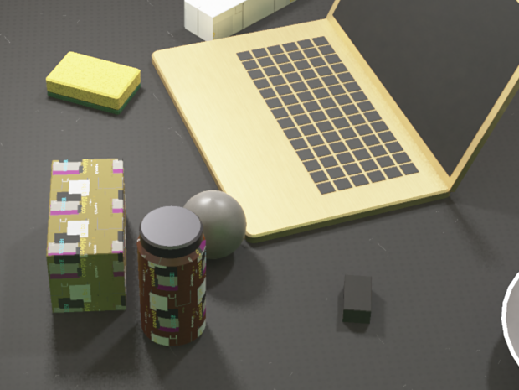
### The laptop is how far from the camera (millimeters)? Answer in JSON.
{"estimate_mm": 1517}

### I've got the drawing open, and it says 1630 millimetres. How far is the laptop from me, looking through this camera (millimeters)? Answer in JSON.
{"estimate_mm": 1630}

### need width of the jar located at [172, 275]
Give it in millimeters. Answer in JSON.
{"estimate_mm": 63}

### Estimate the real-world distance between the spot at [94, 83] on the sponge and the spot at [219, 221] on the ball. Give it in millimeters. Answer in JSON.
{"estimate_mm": 321}

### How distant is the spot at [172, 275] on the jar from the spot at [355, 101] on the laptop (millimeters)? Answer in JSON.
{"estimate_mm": 448}

